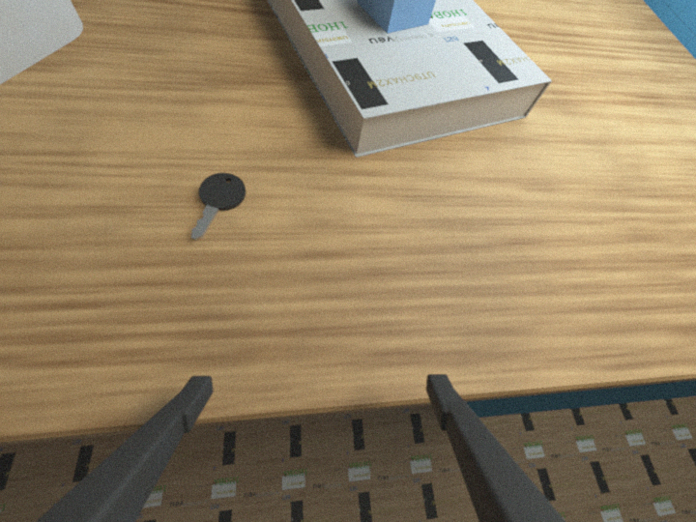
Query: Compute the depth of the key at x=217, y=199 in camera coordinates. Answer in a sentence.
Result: Its depth is about 201 millimeters.
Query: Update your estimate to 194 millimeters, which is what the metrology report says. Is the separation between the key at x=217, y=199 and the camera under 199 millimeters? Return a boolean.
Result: true
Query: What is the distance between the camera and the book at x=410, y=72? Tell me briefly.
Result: 226 millimeters.
